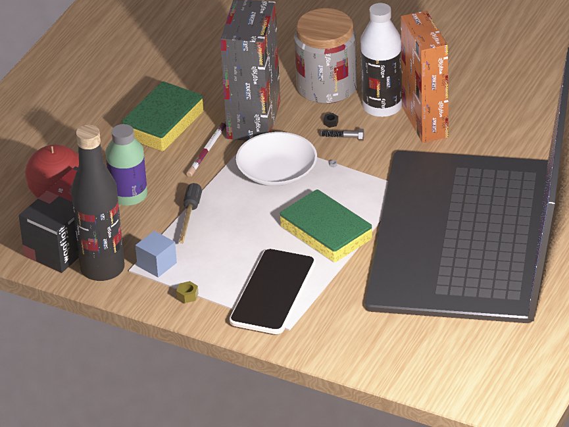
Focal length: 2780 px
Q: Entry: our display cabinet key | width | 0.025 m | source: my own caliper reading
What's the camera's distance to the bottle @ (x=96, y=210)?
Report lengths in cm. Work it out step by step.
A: Physical span ≈ 5.8 cm
Edge pixels: (73, 205), (117, 200)
Span in pixels = √((117 - 73)² + (205 - 200)²) = 44 px
Depth = focal length × physical span / span in pixels = 2780 × 5.8 / 44 = 366.5 cm
